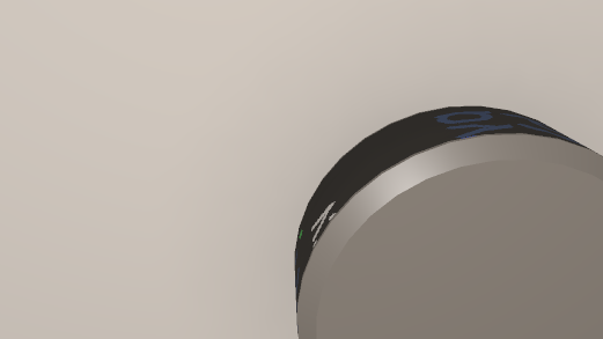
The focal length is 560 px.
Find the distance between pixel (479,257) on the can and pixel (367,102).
about 0.048 m
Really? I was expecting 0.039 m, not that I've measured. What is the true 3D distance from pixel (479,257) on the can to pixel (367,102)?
about 0.048 m
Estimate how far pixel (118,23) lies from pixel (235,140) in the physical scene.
about 0.04 m
